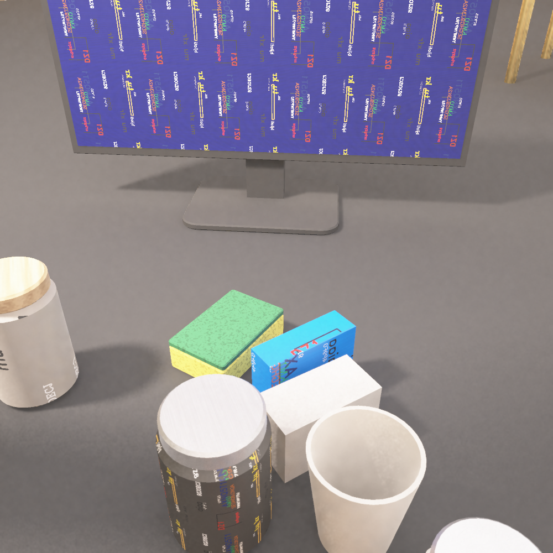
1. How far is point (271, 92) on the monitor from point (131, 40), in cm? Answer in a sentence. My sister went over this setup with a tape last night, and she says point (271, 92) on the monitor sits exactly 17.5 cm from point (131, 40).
It comes to 17.5 cm.
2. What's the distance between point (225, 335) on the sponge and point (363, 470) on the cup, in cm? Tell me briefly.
Straight line: 16.8 cm.
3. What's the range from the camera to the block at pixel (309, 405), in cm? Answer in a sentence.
It's 36.8 cm away.
